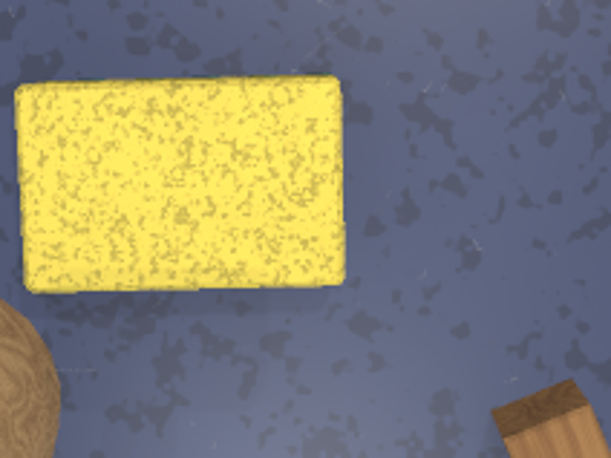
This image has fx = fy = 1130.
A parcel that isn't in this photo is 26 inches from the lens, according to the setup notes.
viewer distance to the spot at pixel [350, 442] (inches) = 16
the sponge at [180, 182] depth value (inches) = 14
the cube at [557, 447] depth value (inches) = 15
